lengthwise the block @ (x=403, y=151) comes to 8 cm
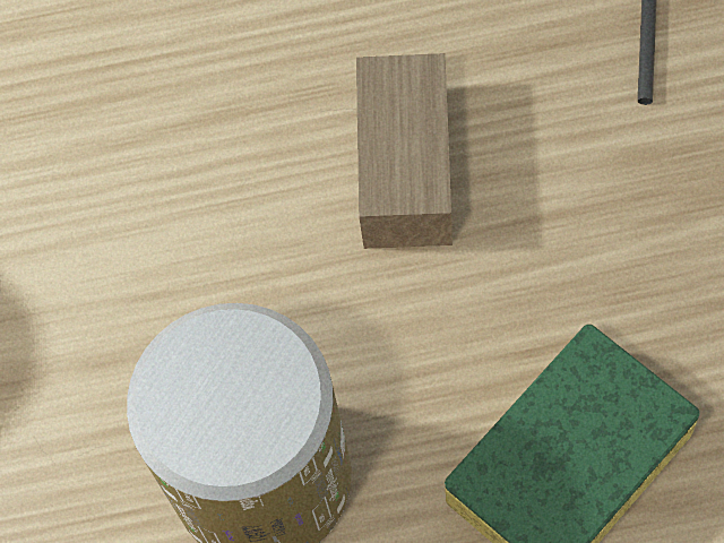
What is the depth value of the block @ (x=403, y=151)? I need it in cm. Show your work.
Actual span = 8.0 cm (your figure)
Opposite edges: (399, 56), (406, 246)
Apparent span = √((406 − 399)² + (246 − 56)²) = 190 px
Focal length ≈ 1780 px
Depth = focal length × actual span / apparent span = 1780 × 8.0 / 190 = 74.9 cm
